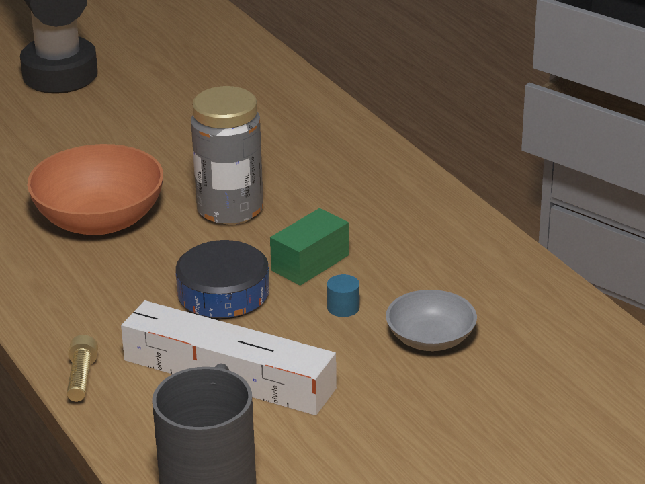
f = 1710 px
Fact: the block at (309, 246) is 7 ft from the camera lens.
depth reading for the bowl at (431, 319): 7 ft
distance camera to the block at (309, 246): 7 ft
